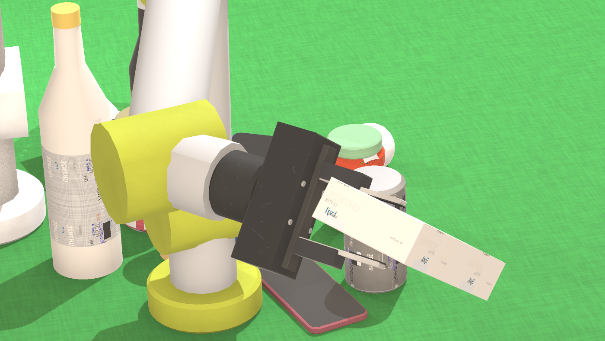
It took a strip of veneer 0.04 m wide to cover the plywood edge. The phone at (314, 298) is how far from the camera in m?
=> about 2.35 m
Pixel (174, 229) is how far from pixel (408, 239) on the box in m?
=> about 0.54 m
